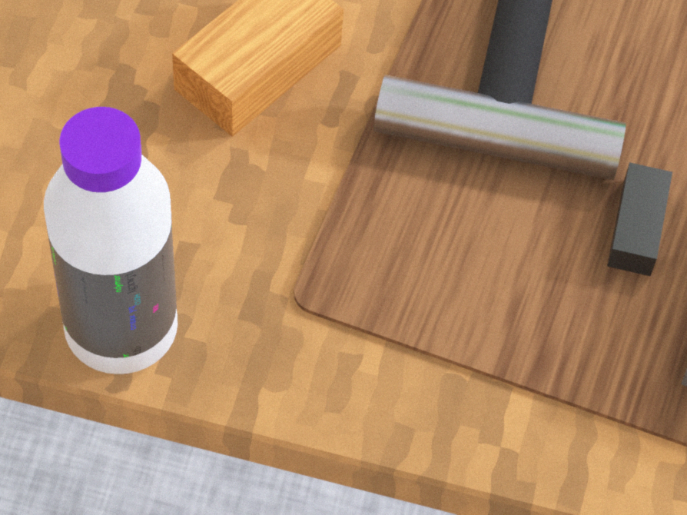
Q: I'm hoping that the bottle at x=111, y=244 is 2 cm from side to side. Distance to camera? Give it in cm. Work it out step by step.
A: True size ≈ 4.8 cm
Endpoints: (49, 244), (171, 235)
Apparent size = √((171 − 49)² + (244 − 235)²) = 122 px
Focal length ≈ 1890 px
Distance = focal length × true size / apparent size = 1890 × 4.8 / 122 = 74.4 cm
